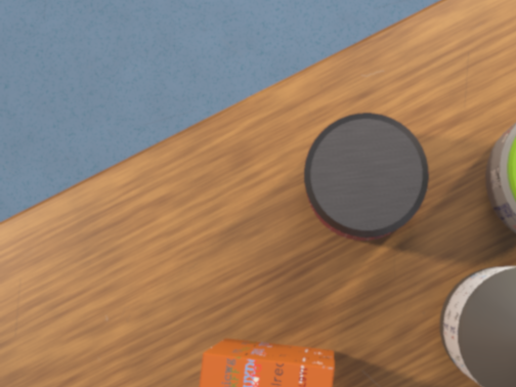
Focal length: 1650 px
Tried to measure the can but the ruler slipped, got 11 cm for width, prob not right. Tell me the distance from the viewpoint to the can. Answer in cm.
97 cm.
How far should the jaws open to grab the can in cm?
7 cm.
